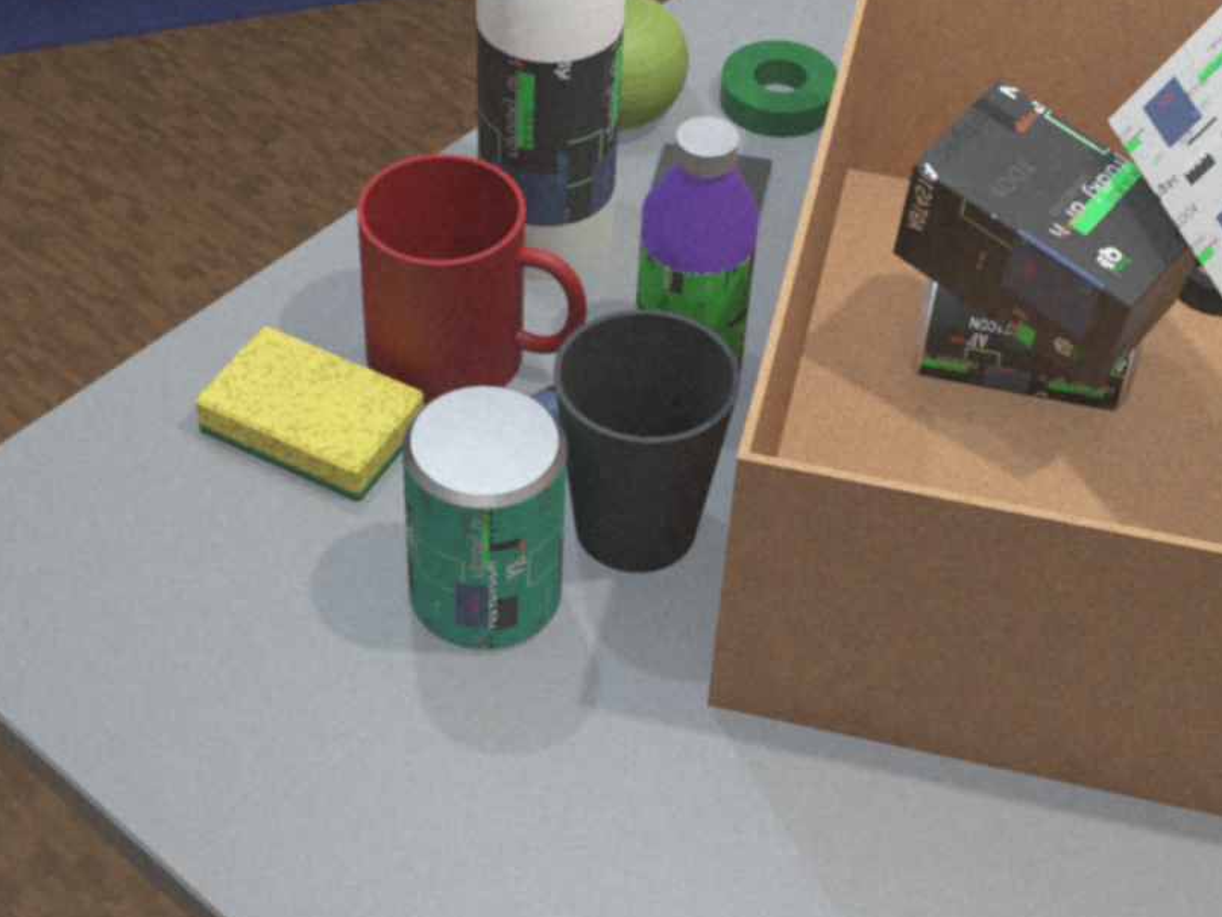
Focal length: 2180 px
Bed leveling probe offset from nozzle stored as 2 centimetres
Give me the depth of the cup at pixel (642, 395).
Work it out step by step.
Actual size ≈ 12.5 cm
Edge pixels: (637, 310), (673, 564)
Apparent size = √((673 − 637)² + (564 − 310)²) = 257 px
Depth = focal length × actual size ÷ apparent size = 2180 × 12.5 ÷ 257 = 106.0 cm
